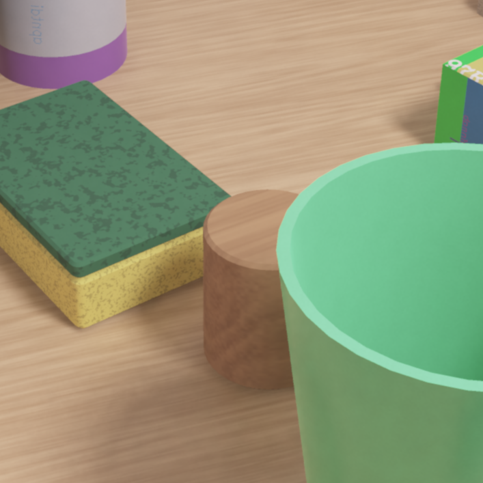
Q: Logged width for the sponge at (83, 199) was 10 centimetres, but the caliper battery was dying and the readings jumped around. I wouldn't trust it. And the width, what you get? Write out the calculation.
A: Depth ~ 48.9 cm
Opposite edges: (13, 260), (150, 130)
Span in pixels = sqrt((150 - 13)**2 + (260 - 130)**2) = 189 px
Focal length ~ 1430 px
Physical span = depth * span in pixels / focal length = 48.9 * 189 / 1430 = 6.5 cm
